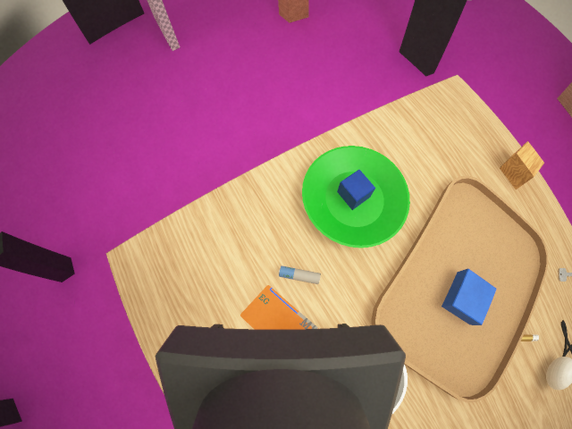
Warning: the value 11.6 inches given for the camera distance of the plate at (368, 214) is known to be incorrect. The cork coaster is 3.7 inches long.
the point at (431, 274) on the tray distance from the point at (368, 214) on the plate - 4.7 inches
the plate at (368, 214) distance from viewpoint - 14.6 inches
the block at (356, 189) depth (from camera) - 13.7 inches
